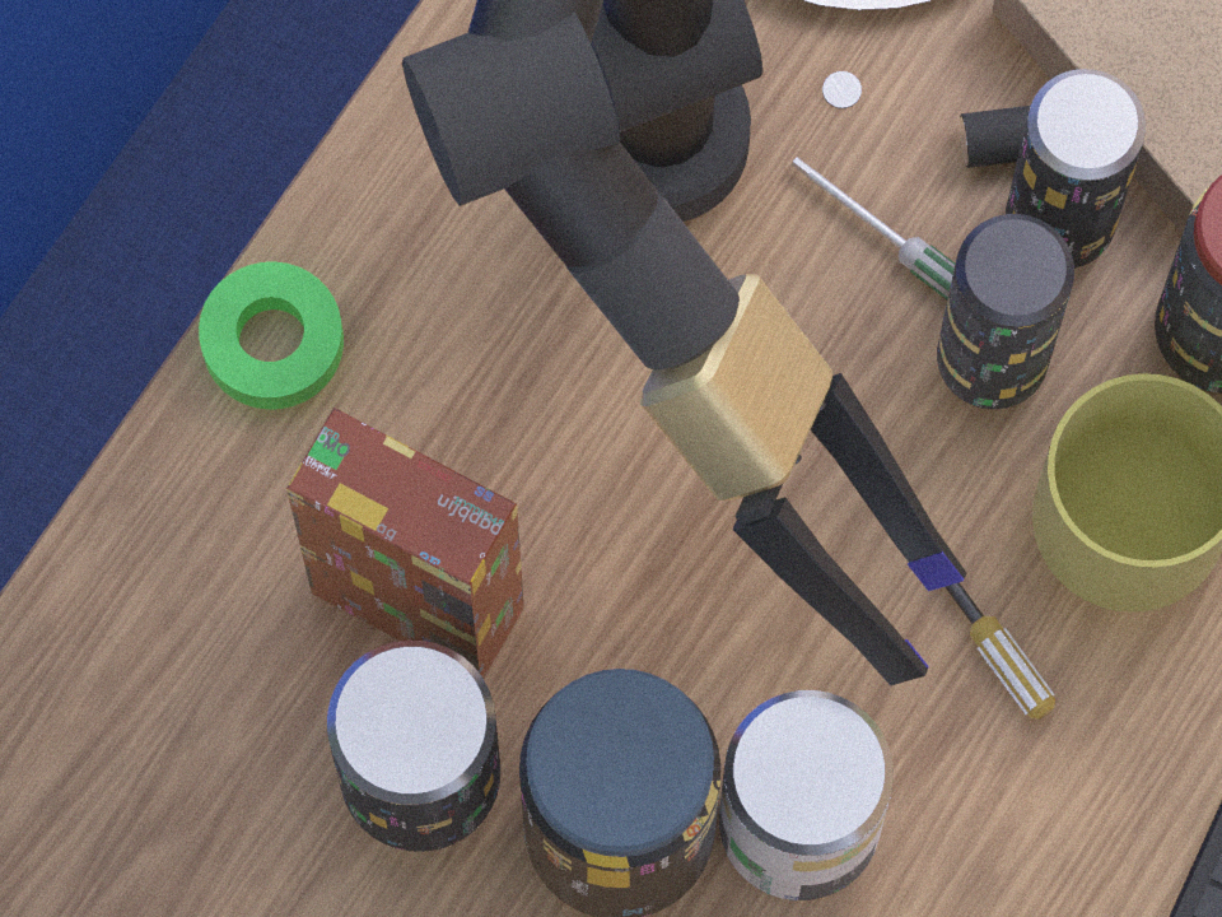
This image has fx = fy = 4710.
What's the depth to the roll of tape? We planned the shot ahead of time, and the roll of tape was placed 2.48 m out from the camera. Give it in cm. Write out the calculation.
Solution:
Depth = 248.0 cm (as stated)
Answer: 248.0 cm
